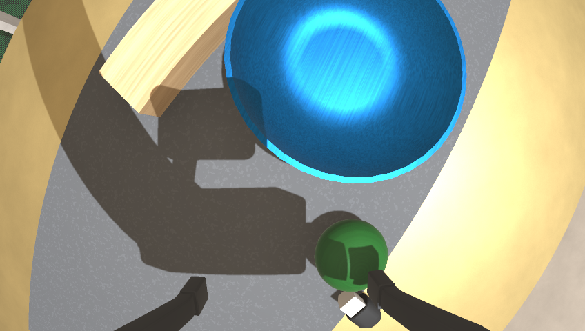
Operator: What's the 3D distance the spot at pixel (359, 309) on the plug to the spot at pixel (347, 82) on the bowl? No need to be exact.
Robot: 14 centimeters
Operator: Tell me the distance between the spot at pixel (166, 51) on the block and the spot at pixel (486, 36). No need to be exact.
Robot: 23 centimeters
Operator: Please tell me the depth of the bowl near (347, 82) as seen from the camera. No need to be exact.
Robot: 16 centimeters
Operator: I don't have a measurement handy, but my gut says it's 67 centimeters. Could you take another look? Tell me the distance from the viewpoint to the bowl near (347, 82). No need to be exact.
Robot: 16 centimeters
